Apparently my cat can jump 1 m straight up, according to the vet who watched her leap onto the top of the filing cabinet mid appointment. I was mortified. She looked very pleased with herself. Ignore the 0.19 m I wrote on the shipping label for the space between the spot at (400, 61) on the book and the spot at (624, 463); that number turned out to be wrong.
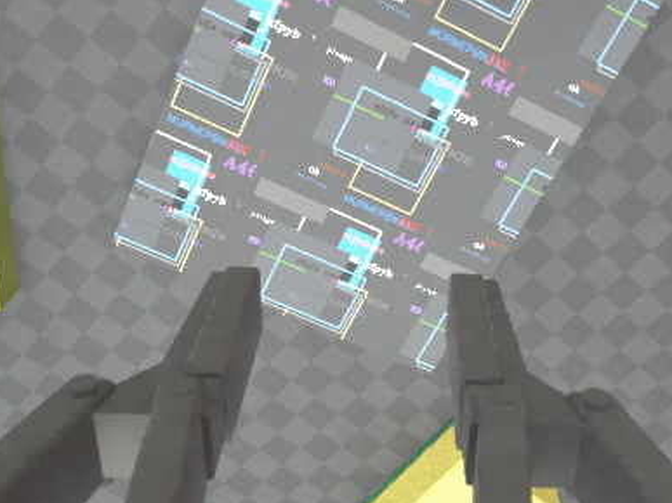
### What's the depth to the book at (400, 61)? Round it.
0.34 m.

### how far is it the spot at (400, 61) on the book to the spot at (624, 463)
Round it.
0.25 m.

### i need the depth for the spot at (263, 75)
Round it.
0.34 m.

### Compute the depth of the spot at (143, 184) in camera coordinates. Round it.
0.37 m.

